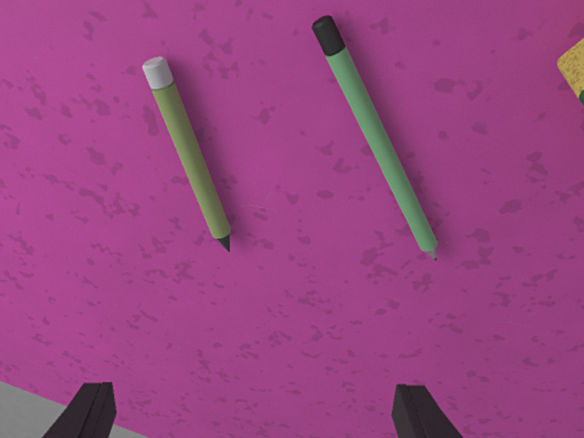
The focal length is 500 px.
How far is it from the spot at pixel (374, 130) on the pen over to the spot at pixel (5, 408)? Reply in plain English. As the crow flies, the spot at pixel (374, 130) on the pen to the spot at pixel (5, 408) is 83.9 inches.
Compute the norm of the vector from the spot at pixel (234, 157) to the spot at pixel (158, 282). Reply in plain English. The vector from the spot at pixel (234, 157) to the spot at pixel (158, 282) has a length of 4.5 inches.
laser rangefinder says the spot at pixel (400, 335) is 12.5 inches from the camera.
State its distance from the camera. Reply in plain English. The spot at pixel (400, 335) has a depth from the camera of 12.5 inches.
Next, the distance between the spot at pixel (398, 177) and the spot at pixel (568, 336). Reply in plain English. The distance from the spot at pixel (398, 177) to the spot at pixel (568, 336) is 6 inches.
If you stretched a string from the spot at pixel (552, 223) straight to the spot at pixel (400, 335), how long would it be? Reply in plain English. Measured point to point, the spot at pixel (552, 223) and the spot at pixel (400, 335) are 4.4 inches apart.
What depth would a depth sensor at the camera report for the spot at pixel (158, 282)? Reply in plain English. The distance between the lens and the spot at pixel (158, 282) is 12.5 inches.
